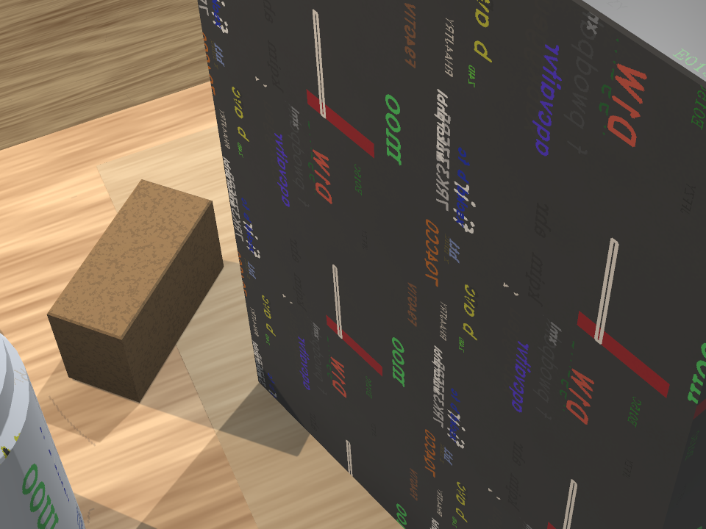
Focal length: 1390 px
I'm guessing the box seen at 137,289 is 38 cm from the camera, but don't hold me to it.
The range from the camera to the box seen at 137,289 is 56.8 cm.
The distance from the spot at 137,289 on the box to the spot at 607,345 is 26.8 cm.
